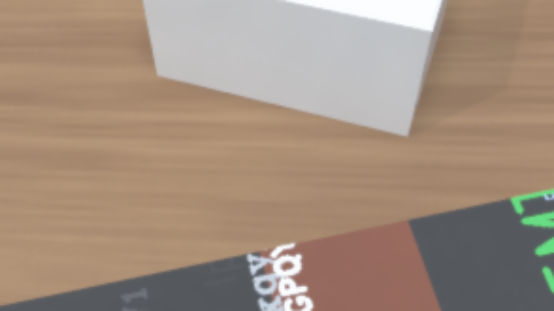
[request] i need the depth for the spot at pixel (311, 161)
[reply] 0.224 metres.
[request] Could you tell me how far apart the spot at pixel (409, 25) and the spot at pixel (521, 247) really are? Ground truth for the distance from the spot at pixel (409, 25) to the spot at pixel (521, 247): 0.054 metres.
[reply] 0.054 metres.
